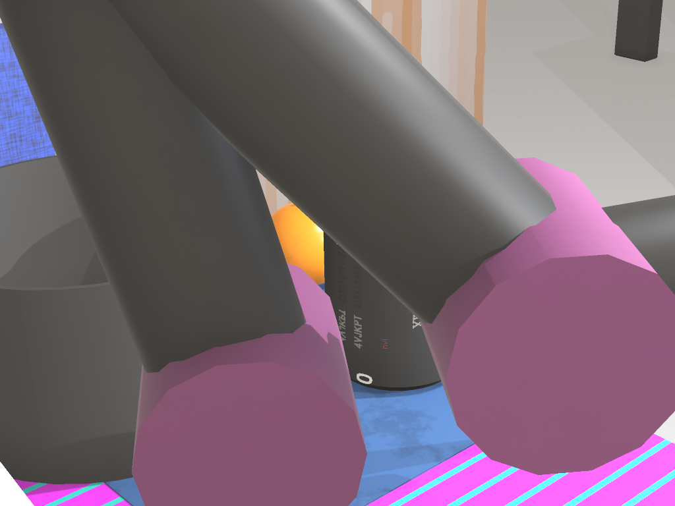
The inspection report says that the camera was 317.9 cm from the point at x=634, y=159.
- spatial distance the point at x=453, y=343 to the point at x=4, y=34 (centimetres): 90.7
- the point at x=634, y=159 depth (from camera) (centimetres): 317.9
